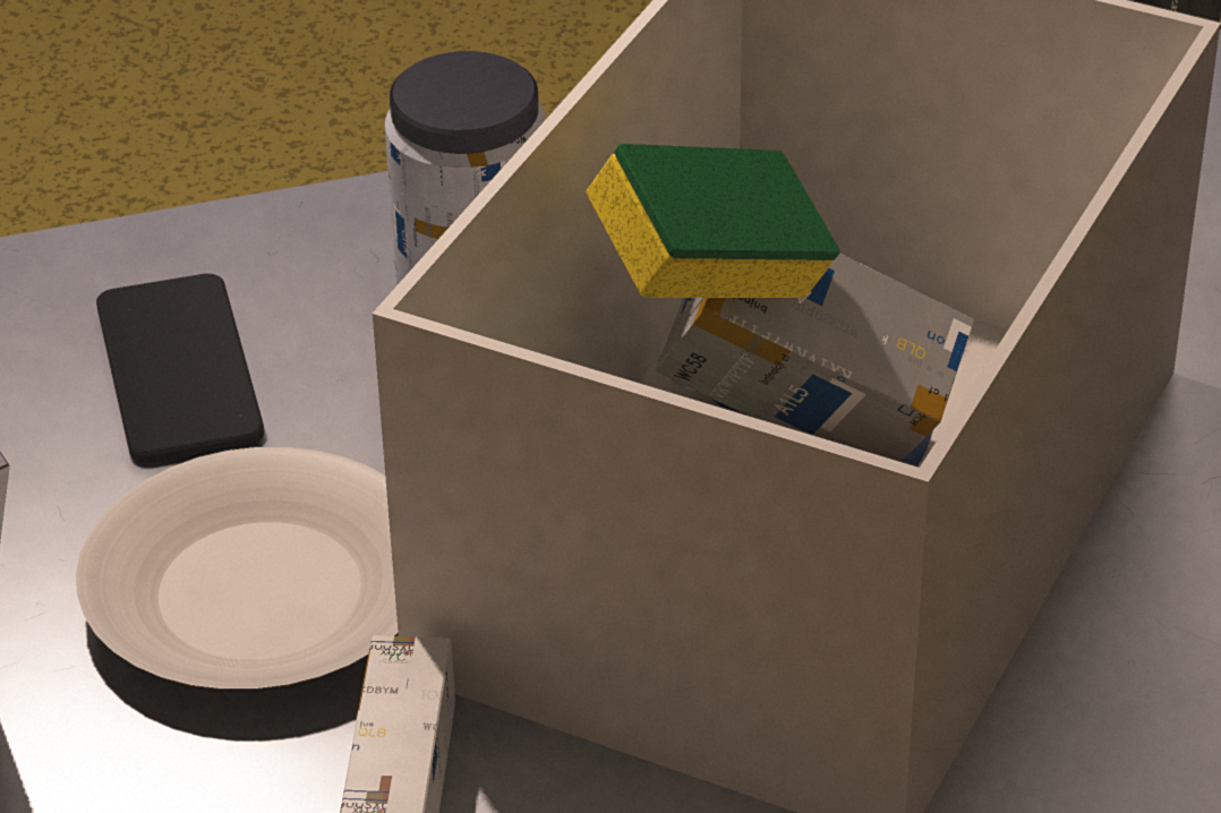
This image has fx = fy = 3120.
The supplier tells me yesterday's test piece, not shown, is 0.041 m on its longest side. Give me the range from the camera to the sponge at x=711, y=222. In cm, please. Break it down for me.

True size ≈ 10.8 cm
Opposite edges: (600, 220), (821, 220)
Apparent size = 821 - 600 = 221 px
Distance from the camera = focal length · true size / apparent size = 3120 · 10.8 / 221 = 152.5 cm
